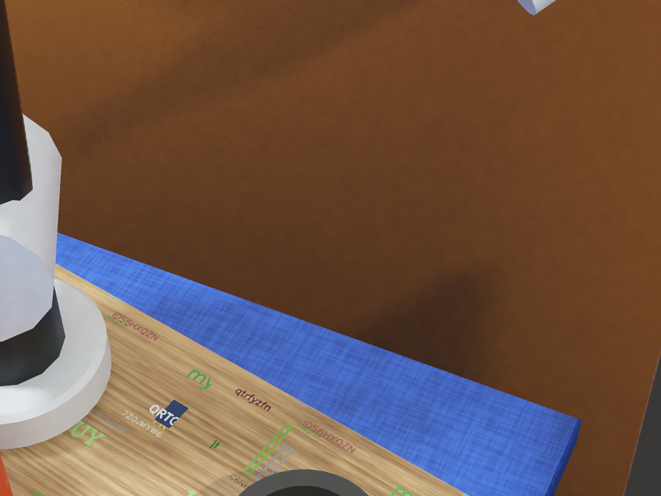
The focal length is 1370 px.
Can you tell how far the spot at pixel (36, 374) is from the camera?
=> About 90.9 cm from the camera.
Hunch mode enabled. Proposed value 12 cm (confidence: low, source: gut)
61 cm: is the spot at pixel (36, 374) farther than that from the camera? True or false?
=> True
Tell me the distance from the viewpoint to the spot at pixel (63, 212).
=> Roughly 157.2 cm from the viewpoint.
